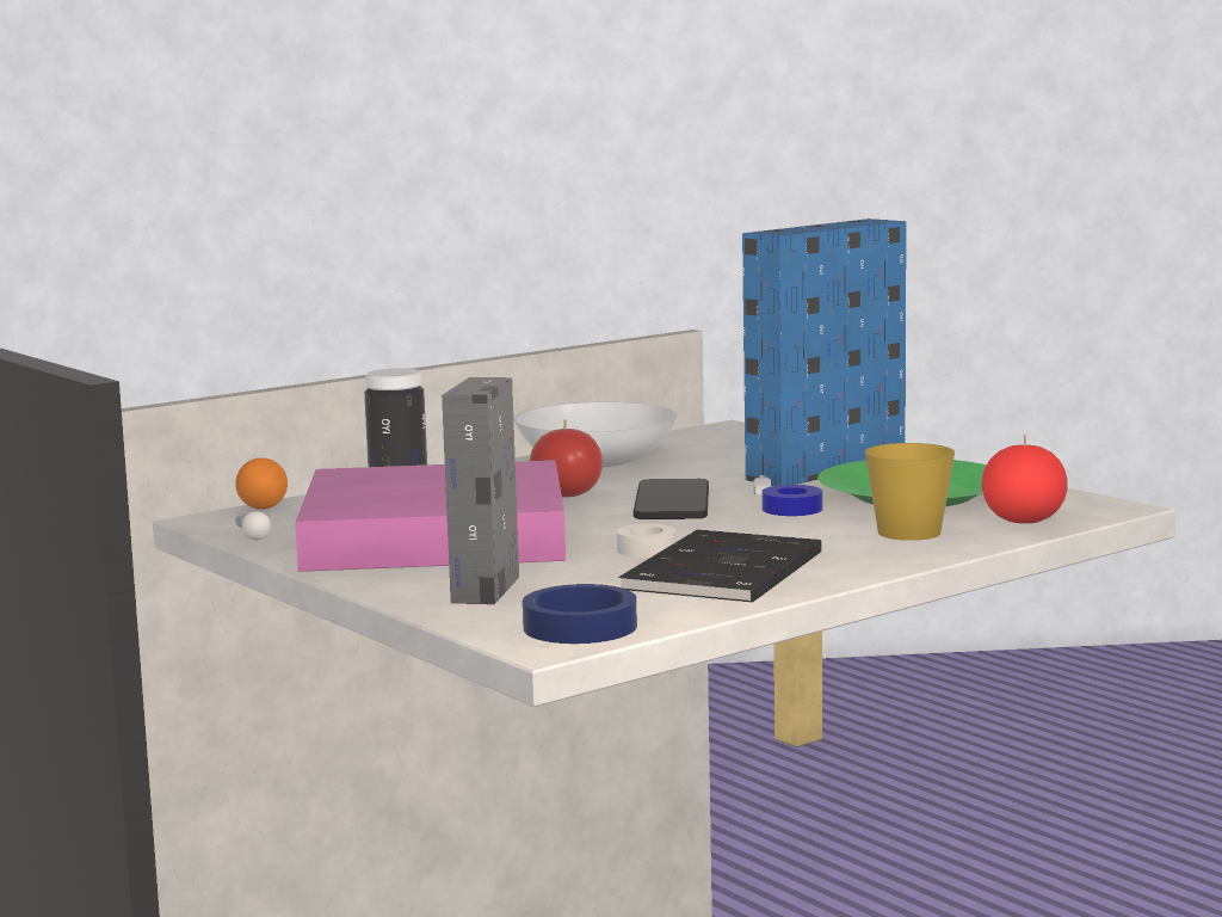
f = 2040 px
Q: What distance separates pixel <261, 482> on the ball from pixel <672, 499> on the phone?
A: Around 0.43 m, point to point.
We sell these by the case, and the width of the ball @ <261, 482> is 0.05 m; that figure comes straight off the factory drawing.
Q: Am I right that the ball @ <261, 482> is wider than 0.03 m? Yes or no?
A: yes
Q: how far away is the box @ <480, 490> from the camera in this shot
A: Depth: 1.72 m.
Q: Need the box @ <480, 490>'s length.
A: 0.19 m end to end.
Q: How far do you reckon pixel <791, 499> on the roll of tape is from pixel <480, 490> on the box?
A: It comes to 0.42 m.
